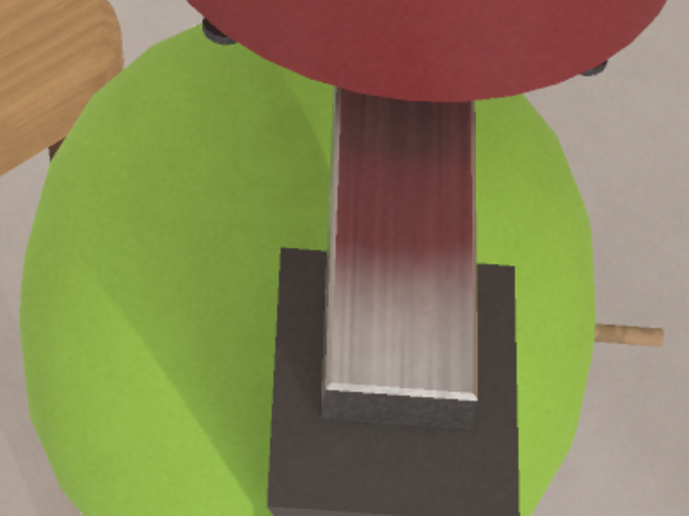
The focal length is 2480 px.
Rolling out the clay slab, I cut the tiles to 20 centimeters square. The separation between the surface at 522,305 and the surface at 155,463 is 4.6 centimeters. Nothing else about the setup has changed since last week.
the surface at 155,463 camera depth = 28.5 centimeters
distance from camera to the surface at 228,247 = 27.8 centimeters
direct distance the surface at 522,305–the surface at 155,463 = 4.6 centimeters
